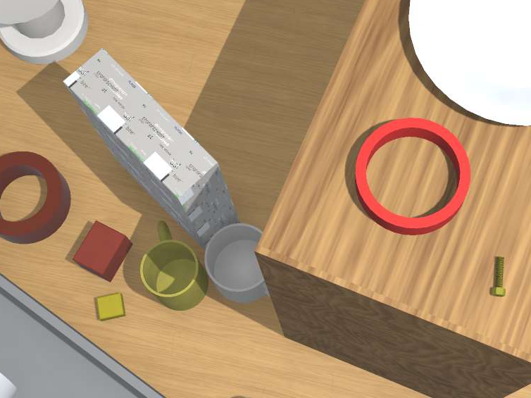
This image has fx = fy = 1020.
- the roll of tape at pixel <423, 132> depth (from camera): 33.3 inches.
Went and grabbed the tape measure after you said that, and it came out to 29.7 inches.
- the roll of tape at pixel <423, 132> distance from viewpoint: 29.7 inches.
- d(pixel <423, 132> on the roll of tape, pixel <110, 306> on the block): 22.1 inches.
